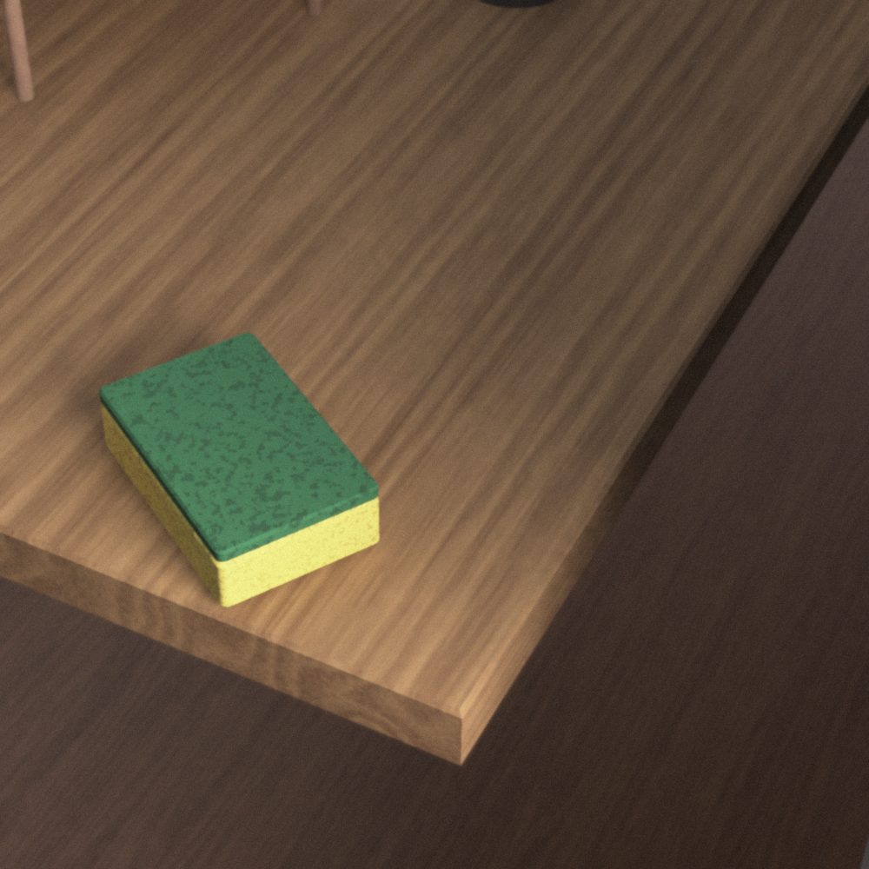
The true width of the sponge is 7 centimetres.
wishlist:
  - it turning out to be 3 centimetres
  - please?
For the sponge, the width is 7 centimetres.
